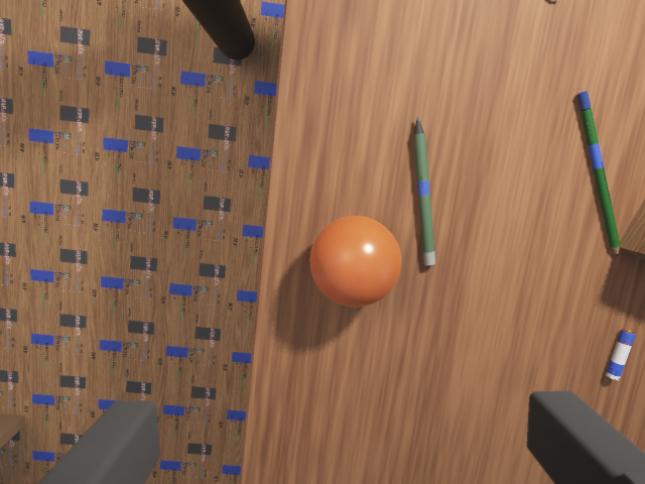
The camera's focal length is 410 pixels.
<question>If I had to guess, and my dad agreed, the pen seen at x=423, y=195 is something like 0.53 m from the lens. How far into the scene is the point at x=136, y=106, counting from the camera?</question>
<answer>1.022 m</answer>
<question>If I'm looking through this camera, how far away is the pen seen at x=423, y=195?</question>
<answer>0.322 m</answer>
